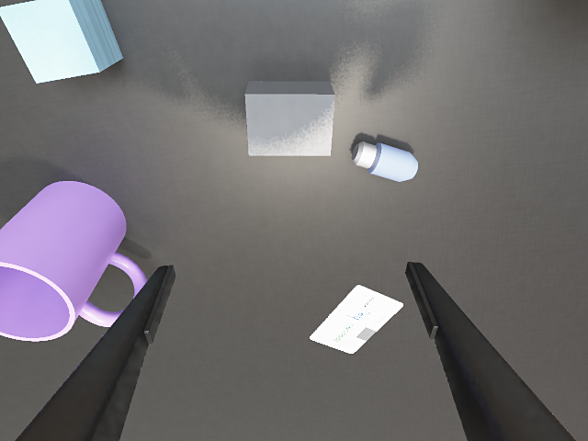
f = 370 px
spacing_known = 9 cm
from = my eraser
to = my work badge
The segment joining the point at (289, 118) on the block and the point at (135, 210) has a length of 15 cm.
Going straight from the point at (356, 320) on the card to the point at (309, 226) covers 12 cm.
